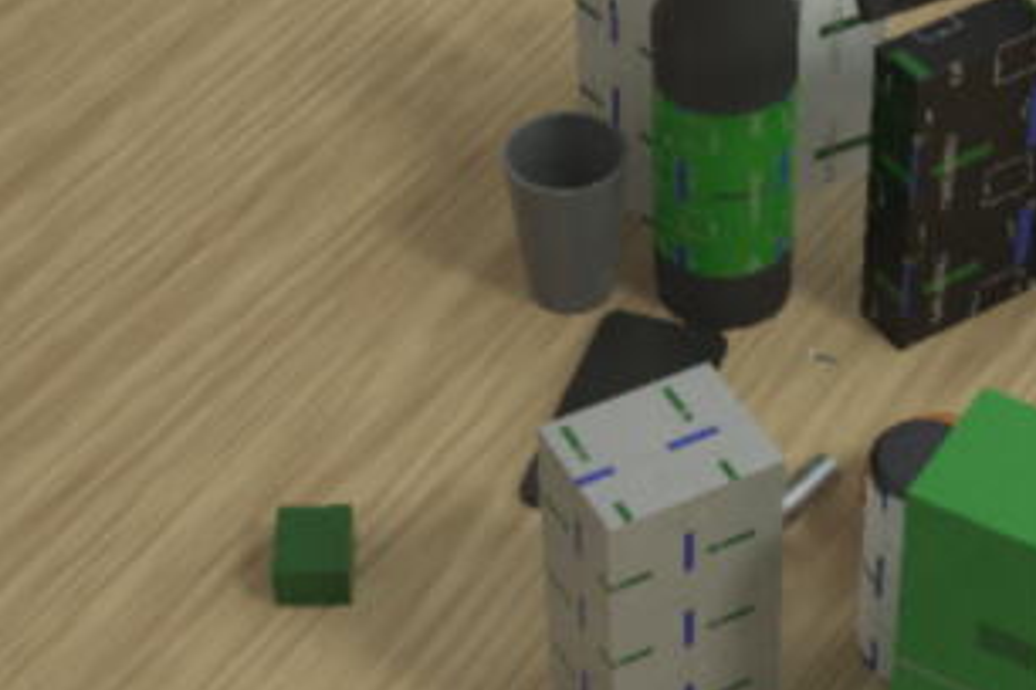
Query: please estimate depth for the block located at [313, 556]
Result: Somewhere near 1.3 meters.
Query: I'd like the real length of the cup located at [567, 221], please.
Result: Roughly 0.1 meters at its longest.
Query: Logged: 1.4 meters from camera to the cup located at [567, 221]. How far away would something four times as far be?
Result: Going by the figure you gave, it's 5.6 meters.
